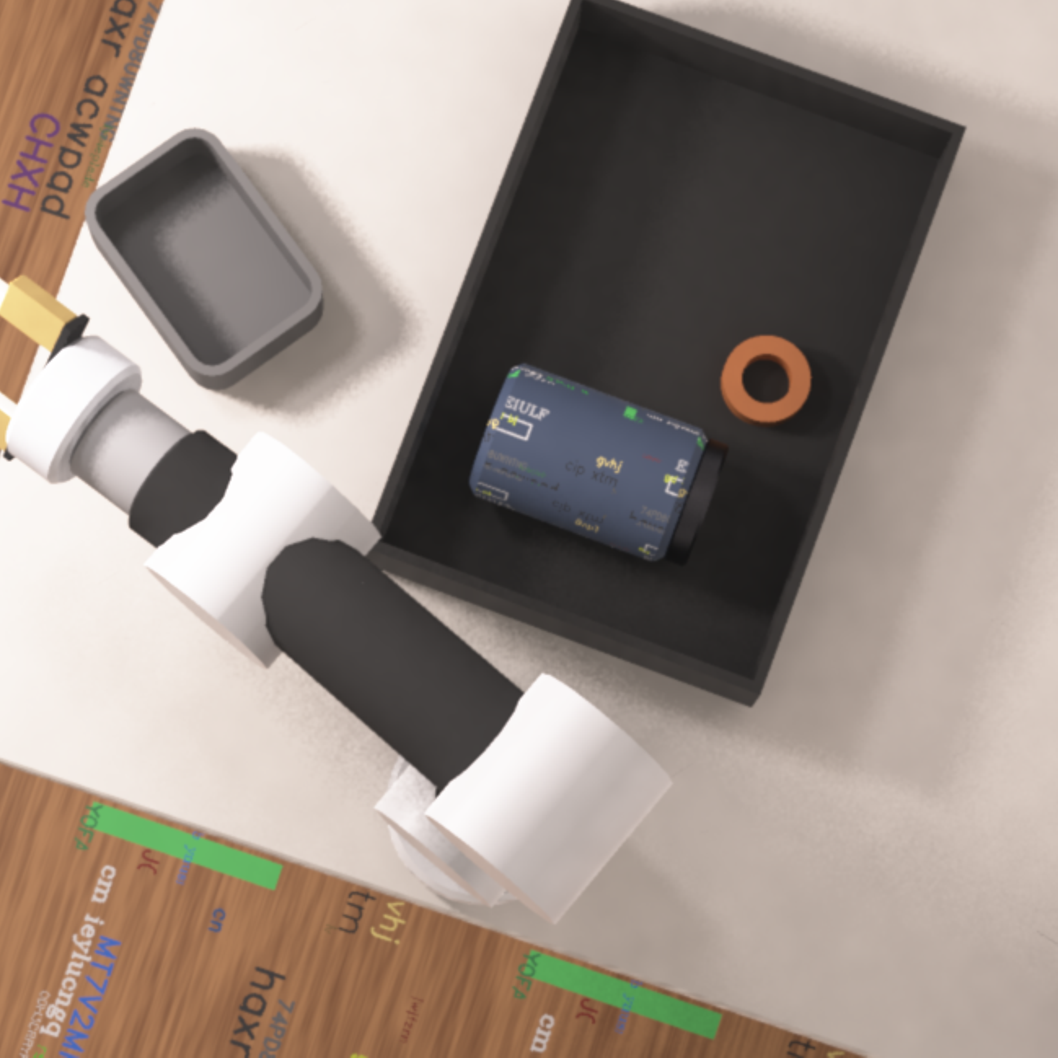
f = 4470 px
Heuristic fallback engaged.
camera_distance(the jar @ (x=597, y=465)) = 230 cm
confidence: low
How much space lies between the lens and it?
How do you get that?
Real span ~ 14.4 cm
Edge pixels: (487, 425), (708, 506)
Span in pixels = sqrt((708 - 487)**2 + (506 - 425)**2) = 235 px
Depth = focal length * real span / span in pixels = 4470 * 14.4 / 235 = 273.9 cm
